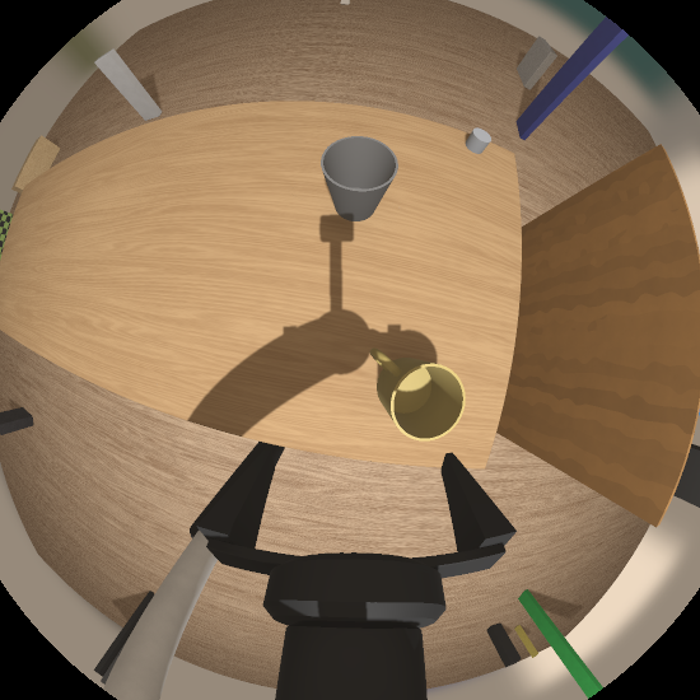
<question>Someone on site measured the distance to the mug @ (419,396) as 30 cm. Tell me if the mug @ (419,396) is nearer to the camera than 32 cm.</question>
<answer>Yes.</answer>
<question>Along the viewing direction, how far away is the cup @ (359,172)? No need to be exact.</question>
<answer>26 cm.</answer>
